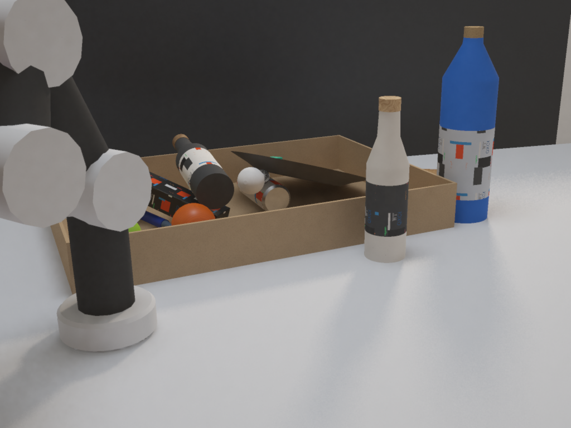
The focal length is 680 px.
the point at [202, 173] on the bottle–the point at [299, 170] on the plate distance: 18 cm.
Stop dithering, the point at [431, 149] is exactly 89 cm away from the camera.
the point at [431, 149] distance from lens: 89 cm.
